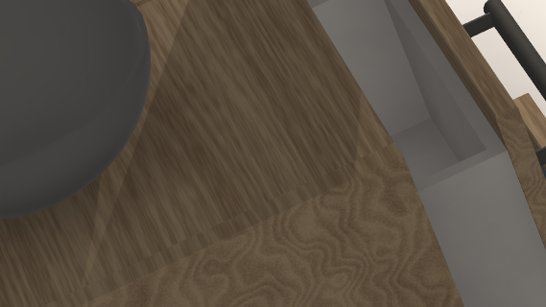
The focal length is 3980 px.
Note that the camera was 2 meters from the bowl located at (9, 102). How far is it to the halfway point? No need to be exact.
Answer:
1 meter
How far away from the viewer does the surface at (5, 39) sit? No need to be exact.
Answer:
2 meters
